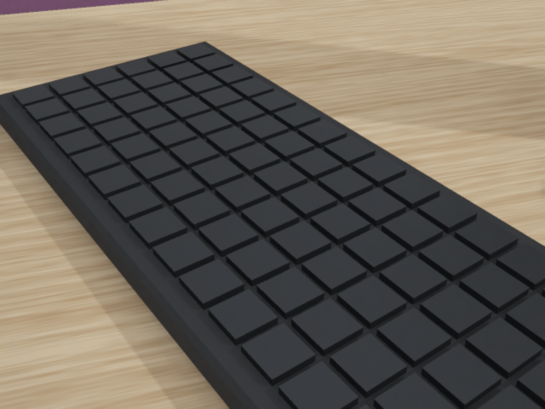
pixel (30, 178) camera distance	306 mm
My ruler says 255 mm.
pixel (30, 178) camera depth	255 mm
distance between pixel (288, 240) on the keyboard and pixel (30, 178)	113 mm
